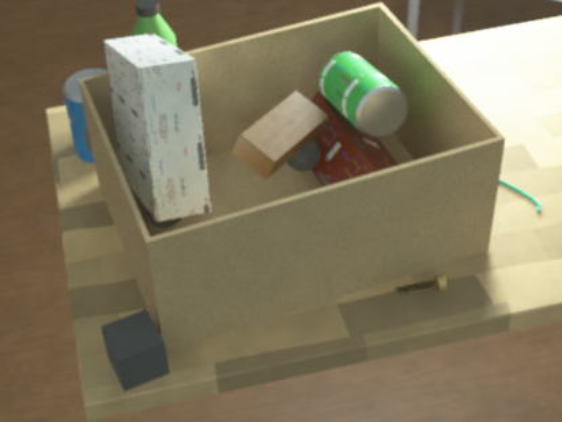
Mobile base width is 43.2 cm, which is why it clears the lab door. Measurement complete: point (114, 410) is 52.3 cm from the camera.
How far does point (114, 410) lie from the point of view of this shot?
52.3 cm

